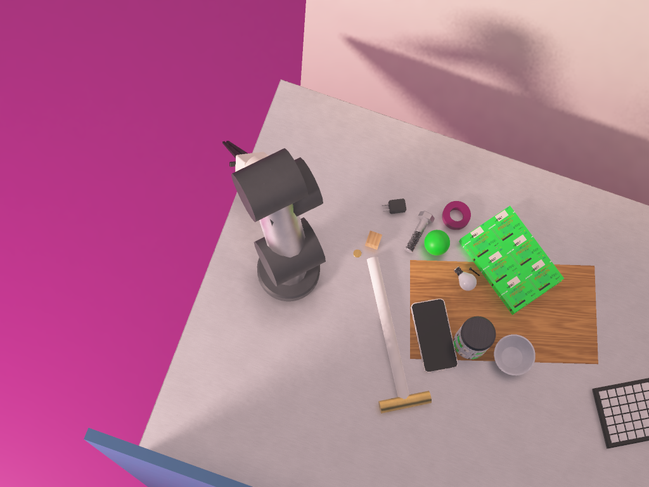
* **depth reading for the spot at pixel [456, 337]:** 265 cm.
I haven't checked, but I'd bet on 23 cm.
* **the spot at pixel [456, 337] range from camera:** 265 cm.
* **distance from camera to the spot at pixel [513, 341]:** 268 cm.
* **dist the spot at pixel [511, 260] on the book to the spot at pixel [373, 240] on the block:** 31 cm.
